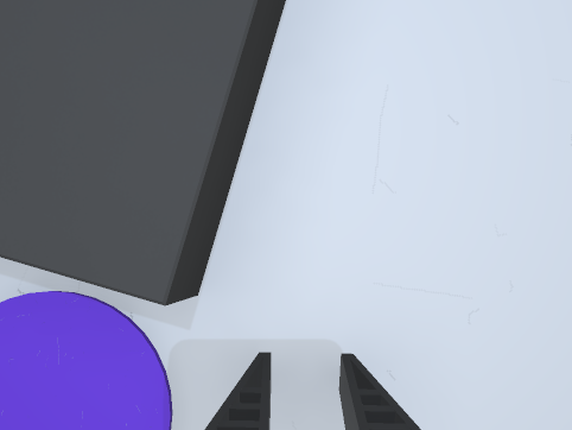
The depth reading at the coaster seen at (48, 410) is 16.8 cm.
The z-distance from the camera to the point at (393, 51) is 19.1 cm.
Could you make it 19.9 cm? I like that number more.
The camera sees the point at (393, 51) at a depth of 19.1 cm.
